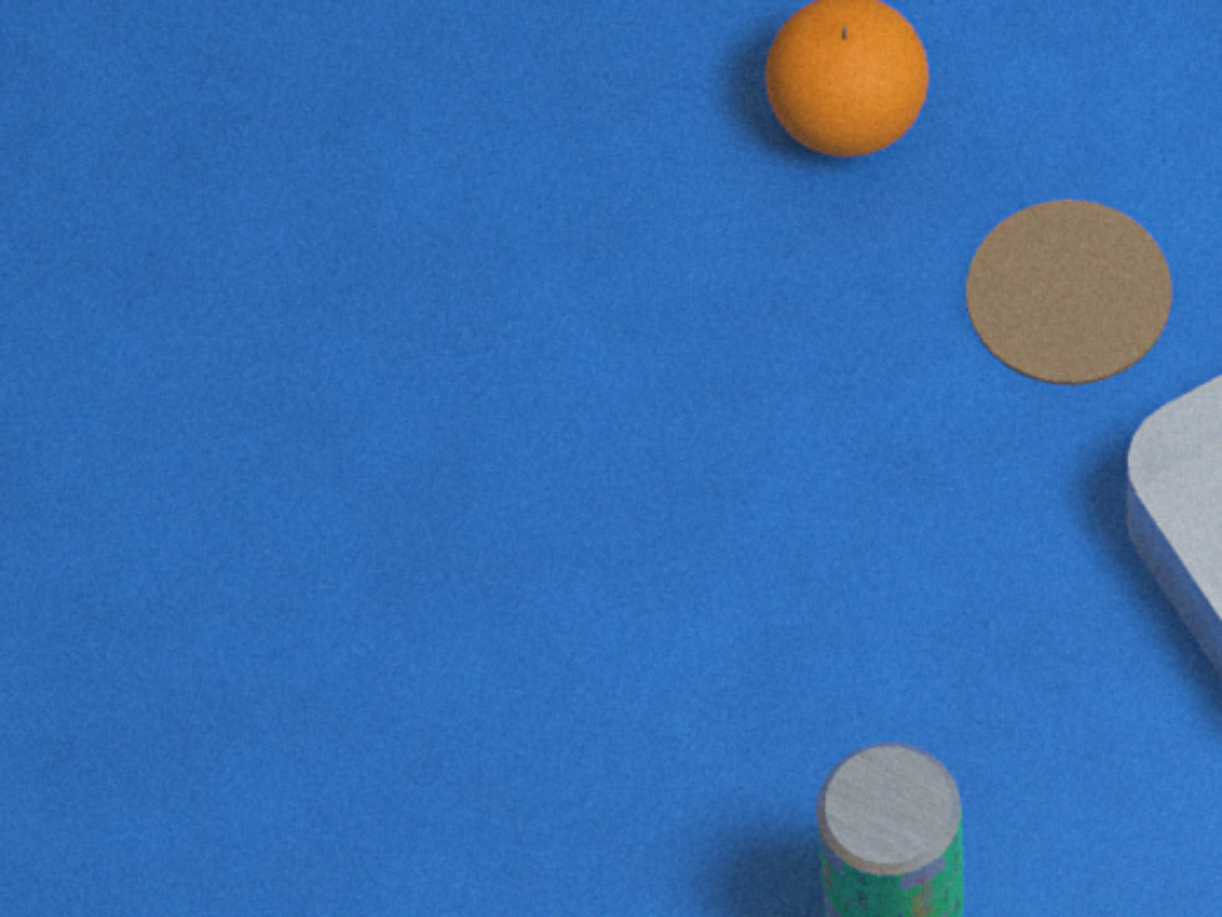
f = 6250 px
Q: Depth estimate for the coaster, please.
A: Somewhere near 3.1 m.
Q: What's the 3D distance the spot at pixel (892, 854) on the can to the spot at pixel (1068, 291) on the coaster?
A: 0.38 m or so.
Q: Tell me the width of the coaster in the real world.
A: 0.1 m wide.
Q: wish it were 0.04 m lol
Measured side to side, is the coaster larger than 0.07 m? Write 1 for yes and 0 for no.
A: 1
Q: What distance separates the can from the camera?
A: The depth is 2.84 m.
